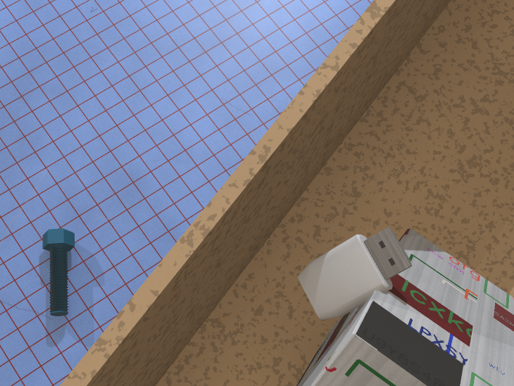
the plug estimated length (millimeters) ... 34
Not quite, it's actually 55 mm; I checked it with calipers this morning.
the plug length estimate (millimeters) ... 55
